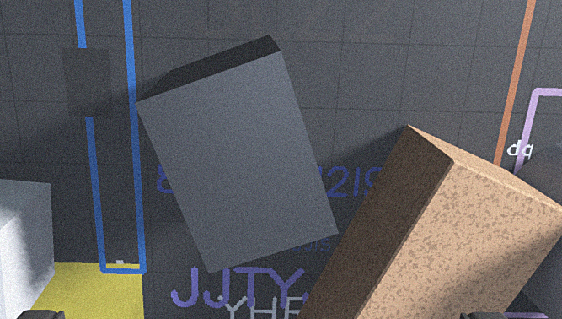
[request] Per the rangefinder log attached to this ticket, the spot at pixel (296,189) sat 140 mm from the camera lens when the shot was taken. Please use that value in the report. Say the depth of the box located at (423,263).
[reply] 171 mm
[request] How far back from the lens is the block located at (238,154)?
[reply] 135 mm
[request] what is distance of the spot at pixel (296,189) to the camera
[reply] 140 mm
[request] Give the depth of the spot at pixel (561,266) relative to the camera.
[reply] 175 mm
